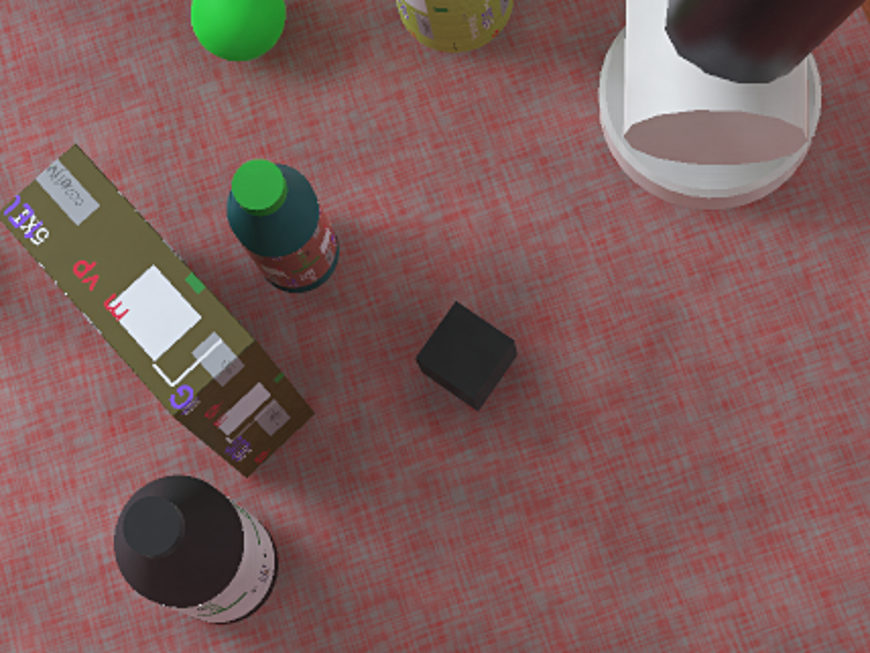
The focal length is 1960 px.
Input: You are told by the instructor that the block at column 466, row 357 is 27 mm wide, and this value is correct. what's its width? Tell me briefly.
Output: 27 mm
